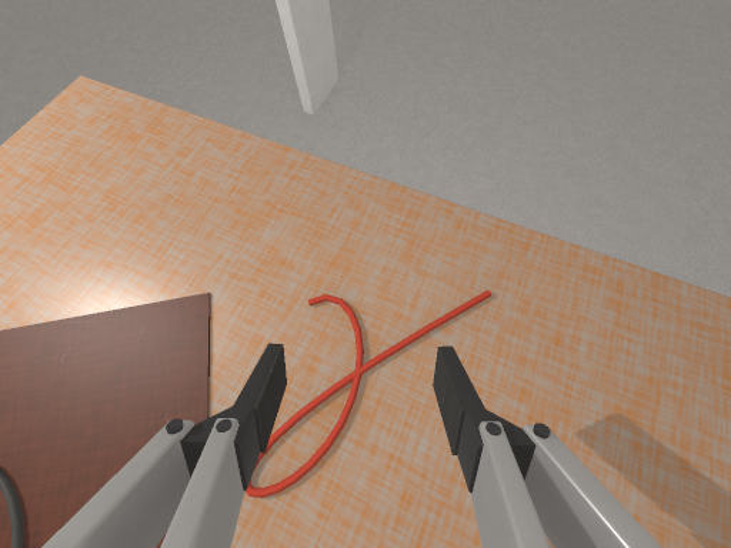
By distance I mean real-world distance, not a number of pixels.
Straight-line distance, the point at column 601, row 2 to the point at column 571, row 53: 53 centimeters.
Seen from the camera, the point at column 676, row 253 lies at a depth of 123 centimeters.
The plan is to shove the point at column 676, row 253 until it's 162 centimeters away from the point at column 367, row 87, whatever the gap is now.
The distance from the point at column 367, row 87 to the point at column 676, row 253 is 157 centimeters.
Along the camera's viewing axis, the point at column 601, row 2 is 186 centimeters out.
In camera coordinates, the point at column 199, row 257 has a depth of 26 centimeters.
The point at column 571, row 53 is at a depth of 170 centimeters.
